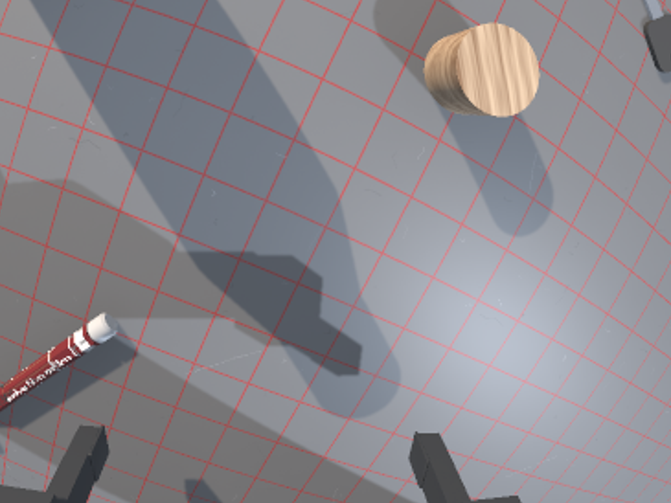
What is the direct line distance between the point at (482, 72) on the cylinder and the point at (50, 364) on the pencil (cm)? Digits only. 17.3
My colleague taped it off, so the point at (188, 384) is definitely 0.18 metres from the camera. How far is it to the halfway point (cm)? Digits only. 9
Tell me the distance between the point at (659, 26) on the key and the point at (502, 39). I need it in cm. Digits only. 10.3
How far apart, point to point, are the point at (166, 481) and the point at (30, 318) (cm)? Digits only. 9.7
